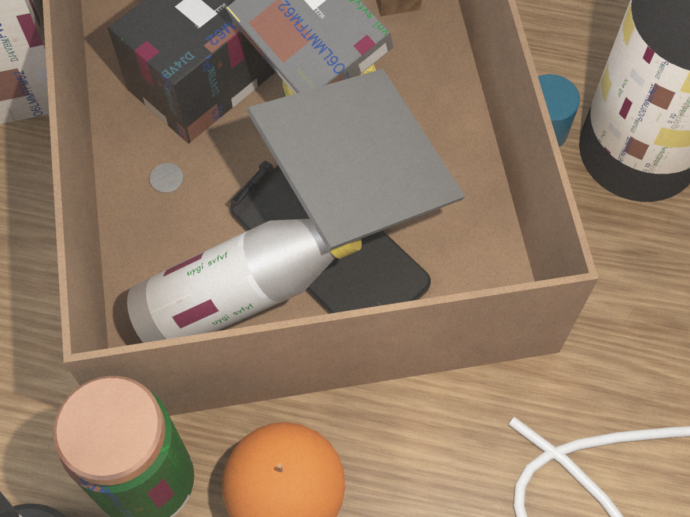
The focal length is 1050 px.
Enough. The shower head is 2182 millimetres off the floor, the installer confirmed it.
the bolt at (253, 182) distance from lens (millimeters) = 733
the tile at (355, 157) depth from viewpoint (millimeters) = 645
